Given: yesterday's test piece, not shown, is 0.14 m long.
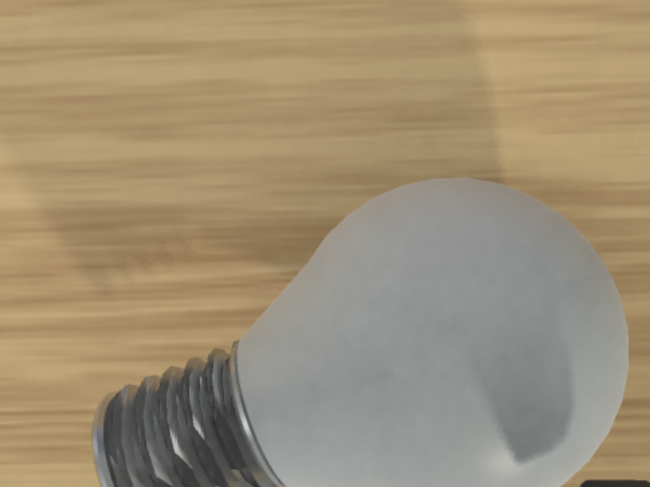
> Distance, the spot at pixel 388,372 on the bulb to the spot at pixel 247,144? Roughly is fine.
0.06 m.
